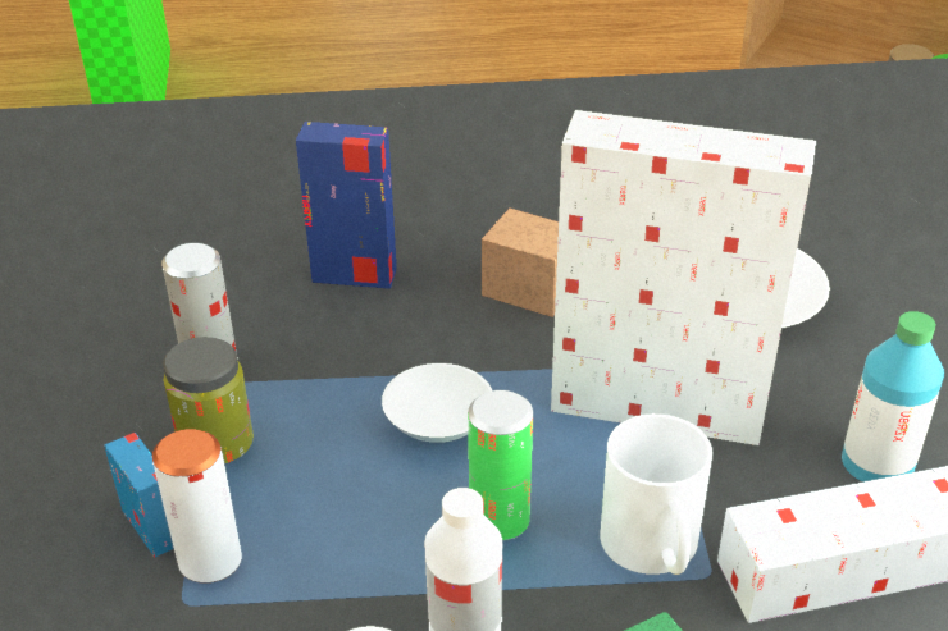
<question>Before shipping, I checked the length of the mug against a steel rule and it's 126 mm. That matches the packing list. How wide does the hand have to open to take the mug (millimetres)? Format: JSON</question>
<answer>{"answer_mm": 78}</answer>
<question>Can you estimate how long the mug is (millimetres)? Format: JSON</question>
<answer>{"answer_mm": 126}</answer>
